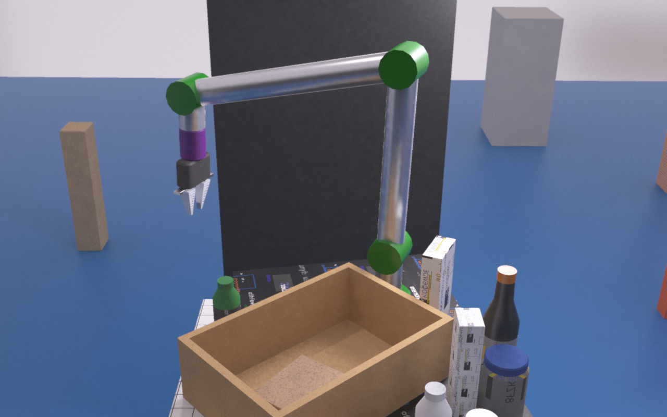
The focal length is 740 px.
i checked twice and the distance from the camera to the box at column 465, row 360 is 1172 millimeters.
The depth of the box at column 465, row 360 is 1172 millimeters.
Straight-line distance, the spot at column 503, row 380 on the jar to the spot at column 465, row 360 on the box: 67 millimeters.
